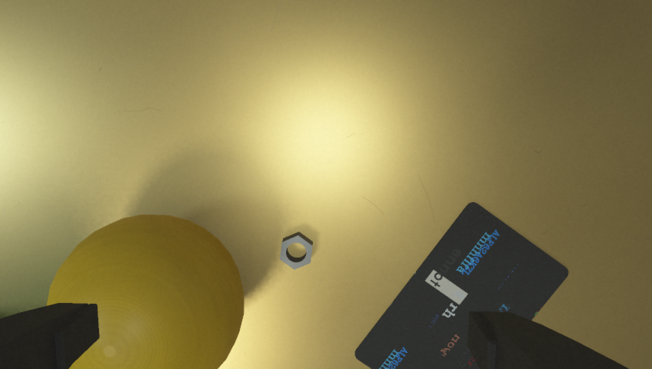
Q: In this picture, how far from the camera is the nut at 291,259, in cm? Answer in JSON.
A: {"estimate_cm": 20.1}
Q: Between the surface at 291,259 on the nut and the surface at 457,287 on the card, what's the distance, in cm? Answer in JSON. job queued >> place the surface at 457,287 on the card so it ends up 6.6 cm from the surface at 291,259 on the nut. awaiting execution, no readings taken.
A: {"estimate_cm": 7.3}
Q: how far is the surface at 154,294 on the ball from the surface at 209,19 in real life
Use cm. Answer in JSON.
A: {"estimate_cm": 11}
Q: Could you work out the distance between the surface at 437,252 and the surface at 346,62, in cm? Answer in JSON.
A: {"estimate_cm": 8.8}
